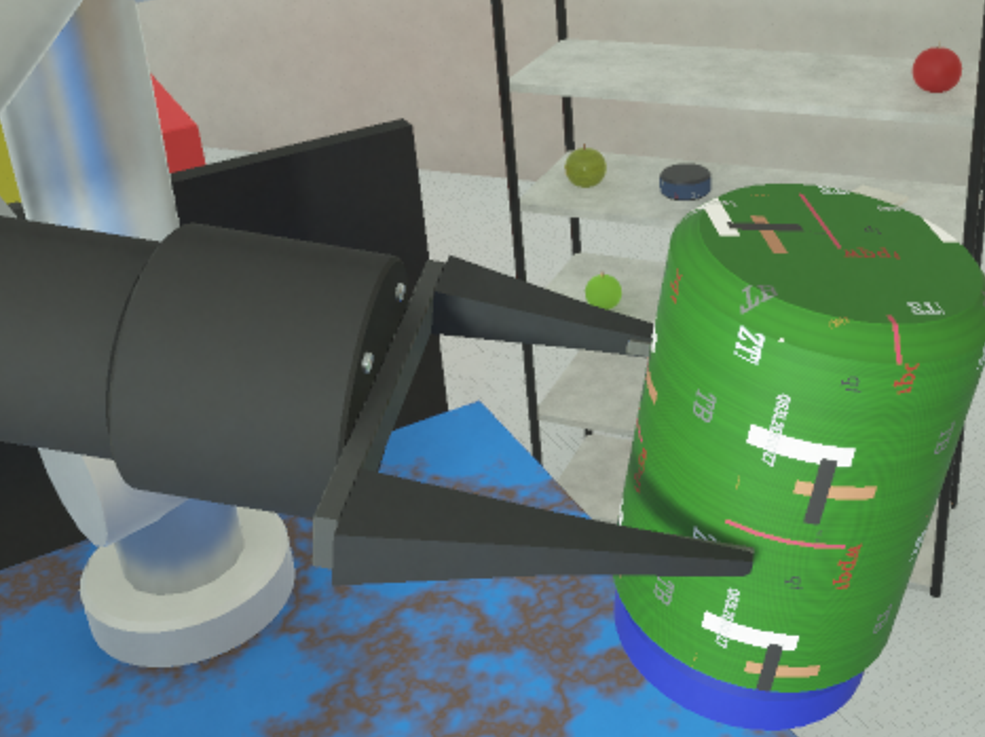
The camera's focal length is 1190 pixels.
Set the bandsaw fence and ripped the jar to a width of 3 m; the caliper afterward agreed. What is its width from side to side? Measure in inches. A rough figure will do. I think there's been a mix-up: it looks like 3 inches, not 3 m.
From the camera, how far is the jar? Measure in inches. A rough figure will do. 10 inches or so.
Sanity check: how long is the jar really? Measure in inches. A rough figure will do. Around 6 inches long.
